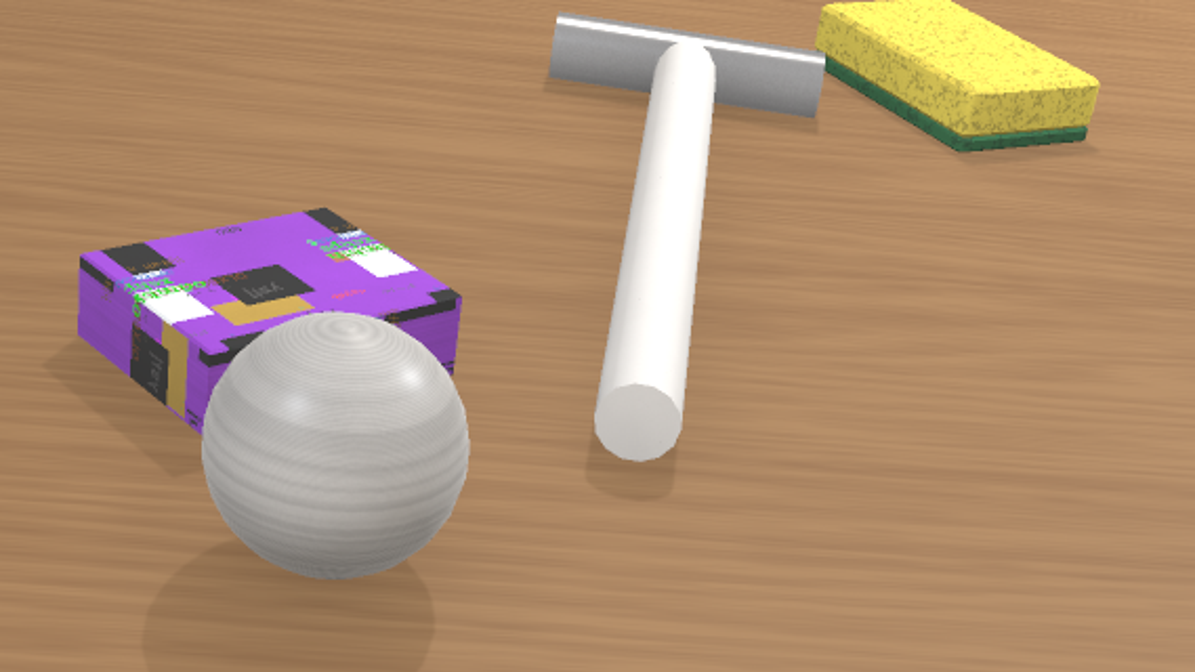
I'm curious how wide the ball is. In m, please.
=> 0.064
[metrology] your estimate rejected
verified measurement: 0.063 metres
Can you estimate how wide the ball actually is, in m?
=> 0.063
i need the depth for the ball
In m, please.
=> 0.509
